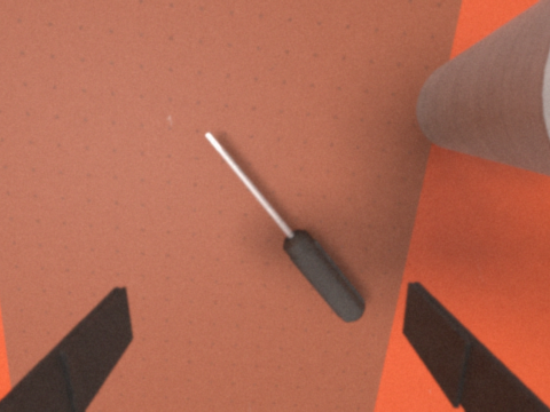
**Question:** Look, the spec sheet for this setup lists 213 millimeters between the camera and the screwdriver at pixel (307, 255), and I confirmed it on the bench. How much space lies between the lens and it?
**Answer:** 213 millimeters

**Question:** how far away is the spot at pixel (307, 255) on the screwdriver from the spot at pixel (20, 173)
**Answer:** about 226 millimeters

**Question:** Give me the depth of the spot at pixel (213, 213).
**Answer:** about 230 millimeters

